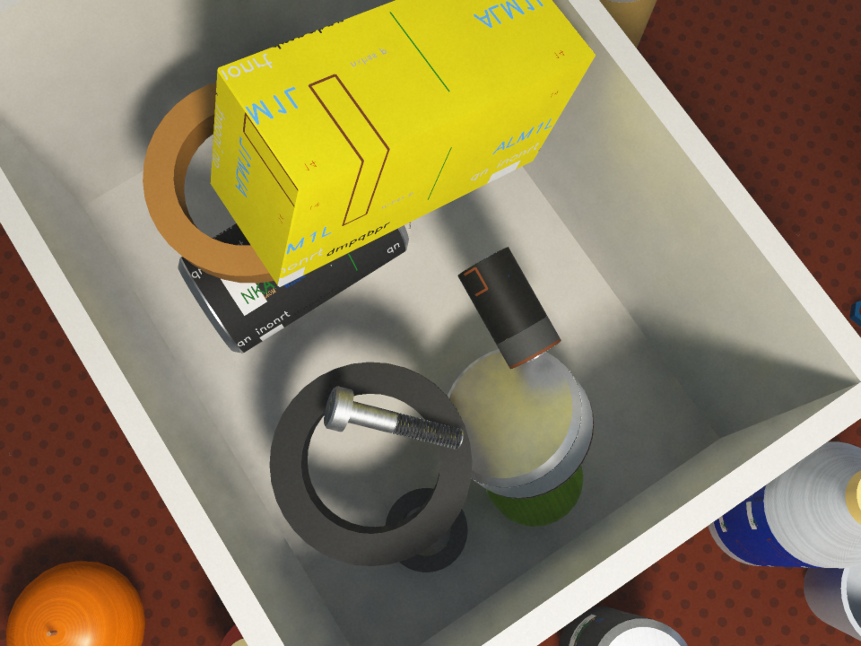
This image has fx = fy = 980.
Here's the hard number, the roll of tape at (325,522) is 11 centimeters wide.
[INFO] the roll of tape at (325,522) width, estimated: 11 centimeters
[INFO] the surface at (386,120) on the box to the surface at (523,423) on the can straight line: 21 centimeters
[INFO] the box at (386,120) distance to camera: 42 centimeters
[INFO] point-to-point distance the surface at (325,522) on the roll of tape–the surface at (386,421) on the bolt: 7 centimeters
